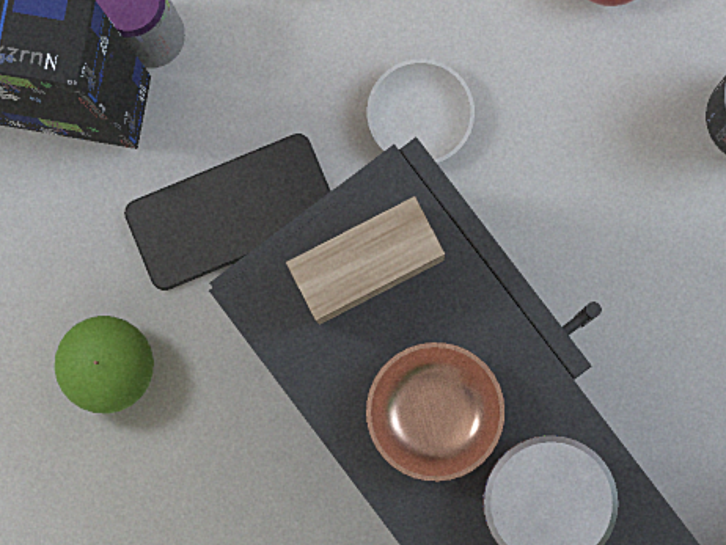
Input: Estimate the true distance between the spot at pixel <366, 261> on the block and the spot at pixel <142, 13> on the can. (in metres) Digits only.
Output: 0.31
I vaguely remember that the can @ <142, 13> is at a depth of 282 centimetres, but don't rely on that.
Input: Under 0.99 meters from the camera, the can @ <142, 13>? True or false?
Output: false
